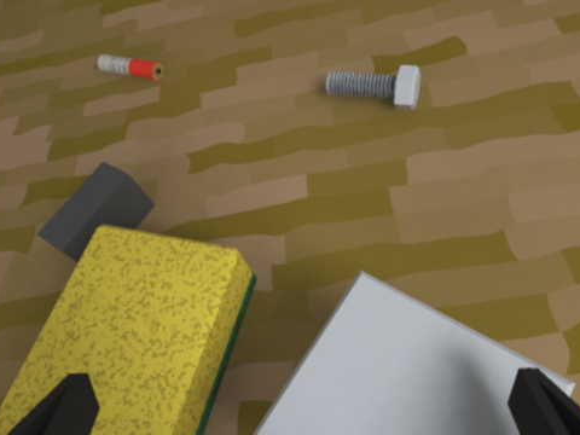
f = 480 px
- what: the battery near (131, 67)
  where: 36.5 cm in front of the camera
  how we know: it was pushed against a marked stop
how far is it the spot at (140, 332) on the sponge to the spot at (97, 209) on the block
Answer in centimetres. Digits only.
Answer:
8.4
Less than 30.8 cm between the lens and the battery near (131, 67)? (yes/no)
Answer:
No
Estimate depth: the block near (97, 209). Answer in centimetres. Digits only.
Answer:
26.8
